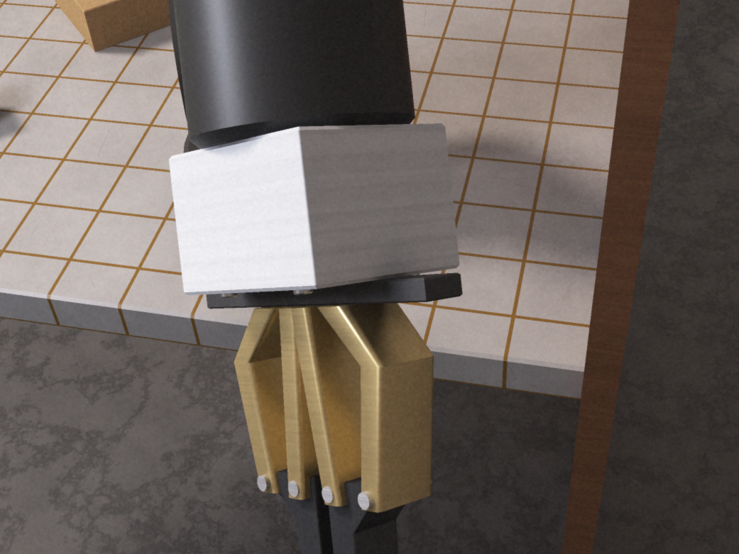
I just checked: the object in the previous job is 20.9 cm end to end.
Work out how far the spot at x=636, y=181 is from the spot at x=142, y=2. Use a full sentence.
The direct distance between the spot at x=636, y=181 and the spot at x=142, y=2 works out to 51.5 cm.
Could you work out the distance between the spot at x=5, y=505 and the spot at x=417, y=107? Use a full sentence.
A string stretched from the spot at x=5, y=505 to the spot at x=417, y=107 would measure 112.3 cm.
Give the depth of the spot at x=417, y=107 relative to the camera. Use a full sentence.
Relative to the camera, the spot at x=417, y=107 sits at a depth of 81.5 cm.
